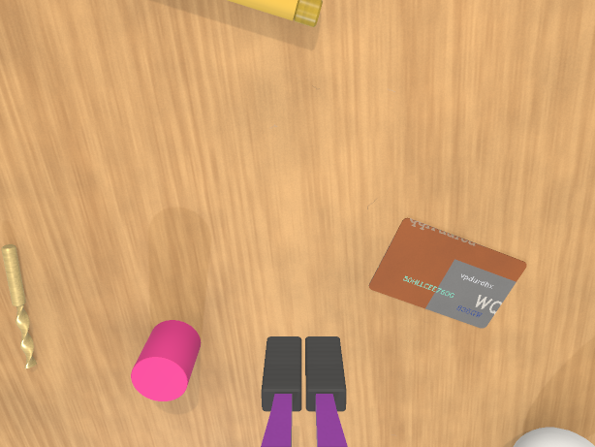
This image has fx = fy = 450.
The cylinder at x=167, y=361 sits 11 inches from the camera.
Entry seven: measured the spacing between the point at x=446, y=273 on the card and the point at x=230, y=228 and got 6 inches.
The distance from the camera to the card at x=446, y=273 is 12 inches.
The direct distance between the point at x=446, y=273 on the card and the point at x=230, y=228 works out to 6 inches.
